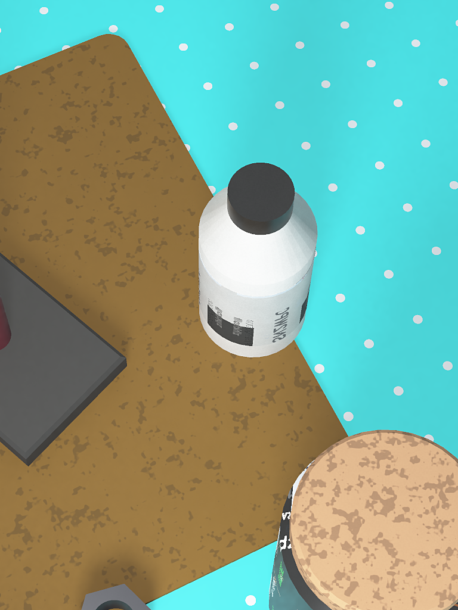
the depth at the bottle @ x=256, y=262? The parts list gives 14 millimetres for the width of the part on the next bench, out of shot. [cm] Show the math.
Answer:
True span ≈ 5.5 cm
Opposite edges: (198, 260), (313, 260)
Span in pixels = 313 - 198 = 115 px
Focal length ≈ 1500 px
Depth = focal length · true span / span in pixels = 1500 · 5.5 / 115 = 71.7 cm
